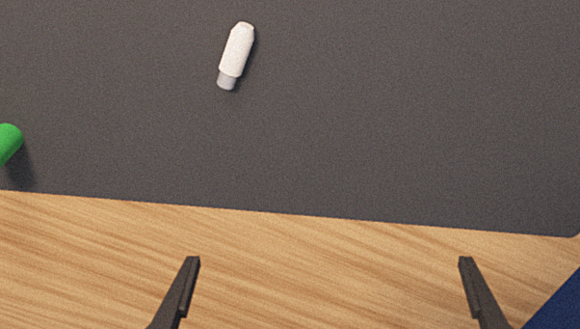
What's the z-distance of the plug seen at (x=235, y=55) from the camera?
Looks like 16.3 in.
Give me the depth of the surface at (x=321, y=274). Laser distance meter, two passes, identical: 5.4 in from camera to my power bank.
It's 21.3 in away.
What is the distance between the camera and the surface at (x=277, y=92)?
It's roughly 17.5 in from the lens.
